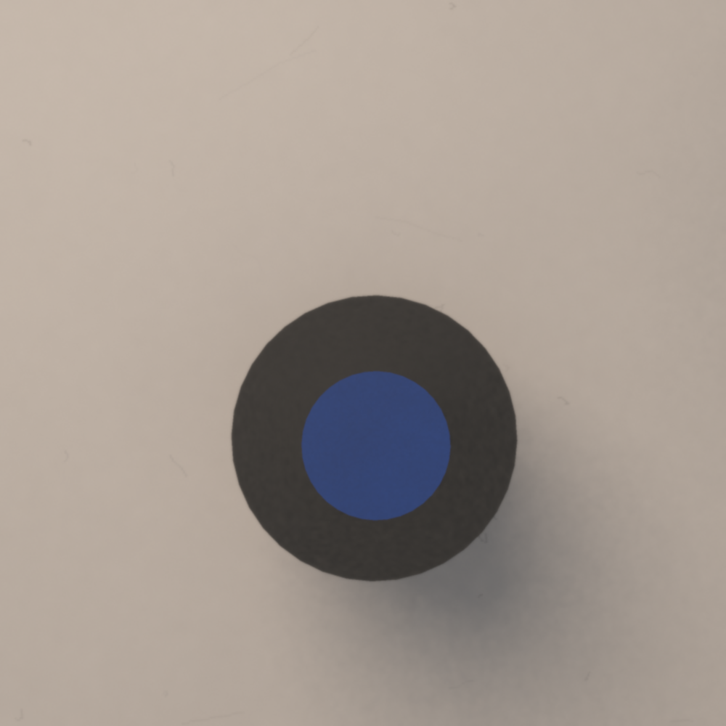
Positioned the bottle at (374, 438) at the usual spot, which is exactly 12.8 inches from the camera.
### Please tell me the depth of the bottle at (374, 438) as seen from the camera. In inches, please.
12.8

